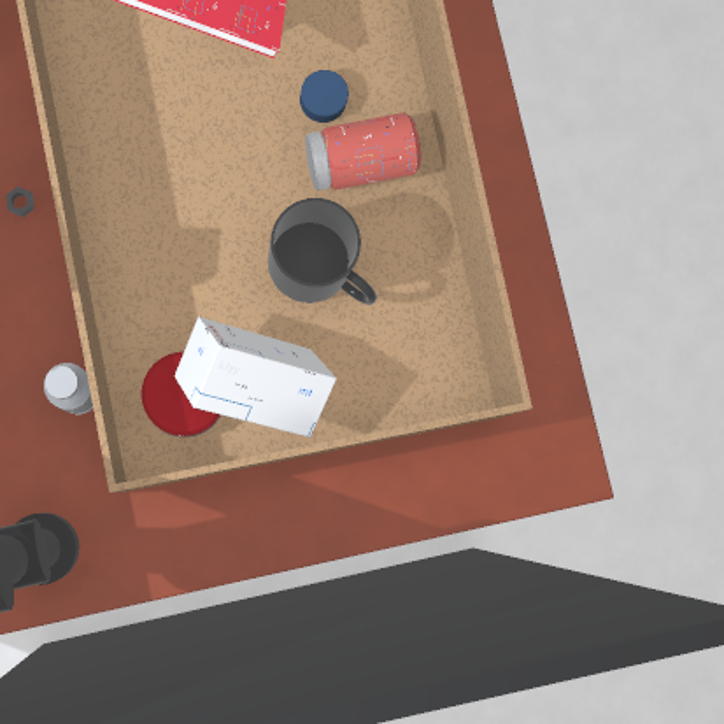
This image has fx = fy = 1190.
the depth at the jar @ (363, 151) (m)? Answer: around 1.185 m
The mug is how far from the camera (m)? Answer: around 1.235 m
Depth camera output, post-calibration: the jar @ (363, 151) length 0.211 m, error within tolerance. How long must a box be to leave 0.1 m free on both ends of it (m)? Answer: 0.411 m
